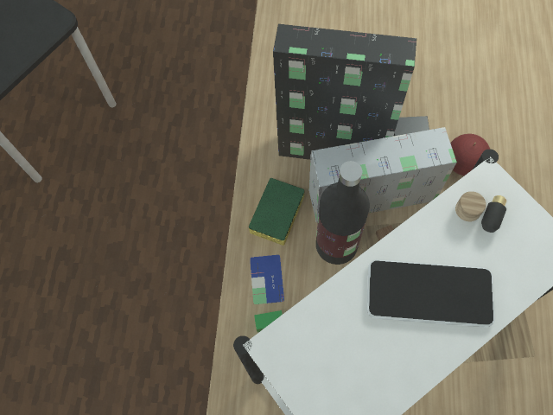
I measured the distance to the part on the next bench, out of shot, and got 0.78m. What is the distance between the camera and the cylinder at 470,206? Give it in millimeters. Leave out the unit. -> 745
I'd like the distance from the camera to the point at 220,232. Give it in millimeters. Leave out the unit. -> 2021
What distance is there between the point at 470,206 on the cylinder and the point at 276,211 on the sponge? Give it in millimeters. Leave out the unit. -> 411
